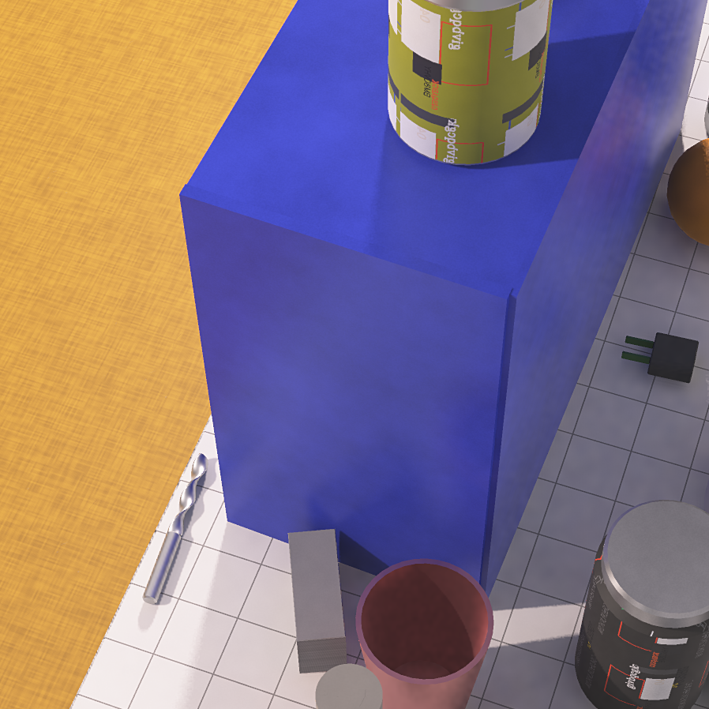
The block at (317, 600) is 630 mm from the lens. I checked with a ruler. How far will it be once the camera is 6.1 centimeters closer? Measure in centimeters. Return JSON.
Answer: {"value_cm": 56.9}
